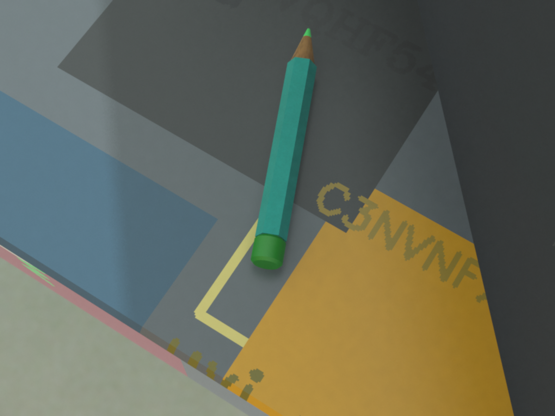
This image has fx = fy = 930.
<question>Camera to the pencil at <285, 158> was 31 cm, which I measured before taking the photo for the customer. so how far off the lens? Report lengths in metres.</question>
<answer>0.31 metres</answer>
